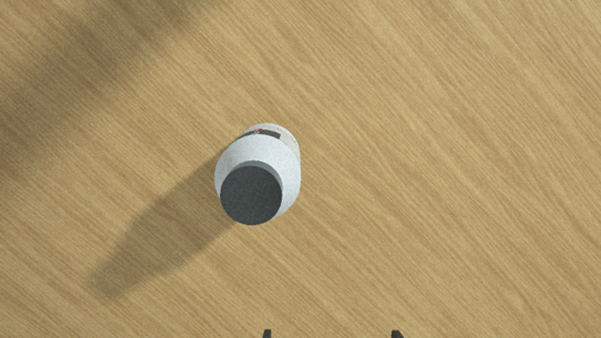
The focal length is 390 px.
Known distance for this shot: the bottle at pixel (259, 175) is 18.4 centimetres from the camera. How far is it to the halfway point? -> 9.2 centimetres.
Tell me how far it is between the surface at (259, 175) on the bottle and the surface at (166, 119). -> ~12.8 centimetres.
